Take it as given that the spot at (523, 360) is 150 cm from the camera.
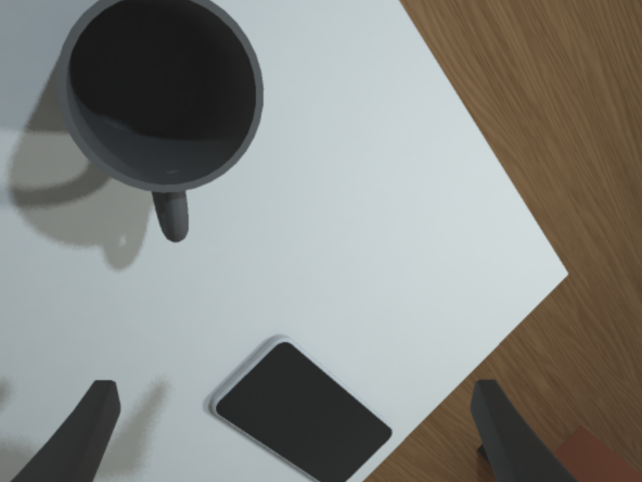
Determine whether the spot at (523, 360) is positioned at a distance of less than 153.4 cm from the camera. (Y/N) Y.
